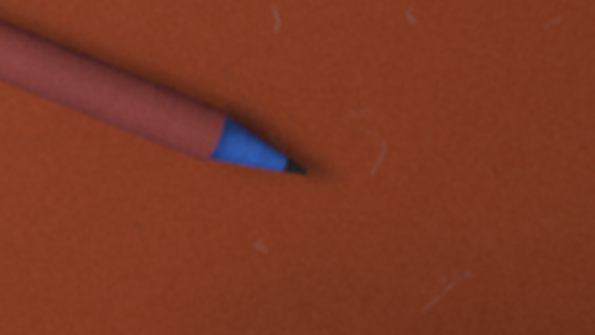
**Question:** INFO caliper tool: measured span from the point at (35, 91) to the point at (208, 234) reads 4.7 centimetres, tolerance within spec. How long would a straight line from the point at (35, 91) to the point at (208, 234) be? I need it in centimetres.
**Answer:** 4.7 centimetres

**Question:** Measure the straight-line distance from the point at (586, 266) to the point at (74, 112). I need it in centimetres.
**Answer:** 10.5 centimetres

